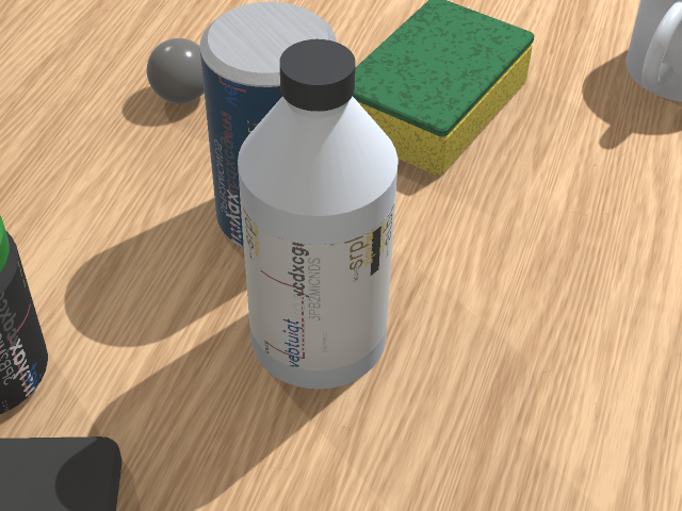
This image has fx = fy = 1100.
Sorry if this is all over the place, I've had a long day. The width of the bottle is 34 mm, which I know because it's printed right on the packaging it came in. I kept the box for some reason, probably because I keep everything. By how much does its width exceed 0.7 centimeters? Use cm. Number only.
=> 2.7
